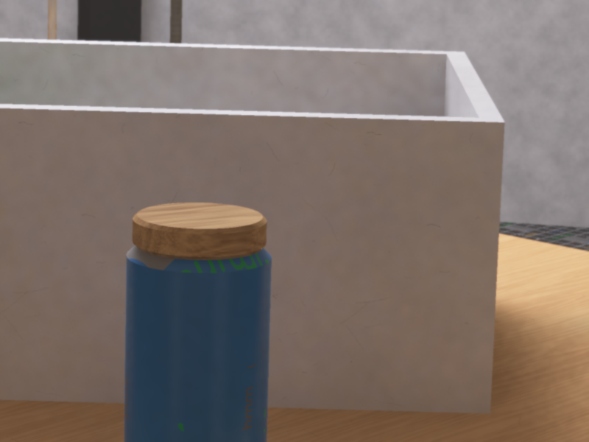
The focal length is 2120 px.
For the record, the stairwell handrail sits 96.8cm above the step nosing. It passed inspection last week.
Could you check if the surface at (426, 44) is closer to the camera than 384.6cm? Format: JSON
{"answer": false}
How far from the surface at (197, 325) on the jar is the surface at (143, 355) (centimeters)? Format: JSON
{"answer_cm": 3.3}
